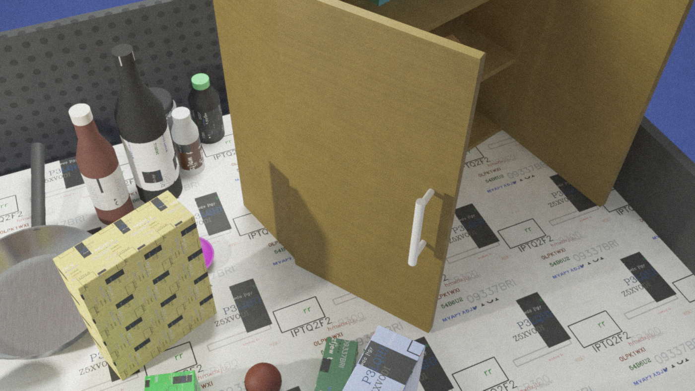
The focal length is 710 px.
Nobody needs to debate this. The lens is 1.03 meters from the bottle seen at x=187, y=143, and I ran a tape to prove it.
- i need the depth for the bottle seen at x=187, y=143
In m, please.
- The depth is 1.03 meters.
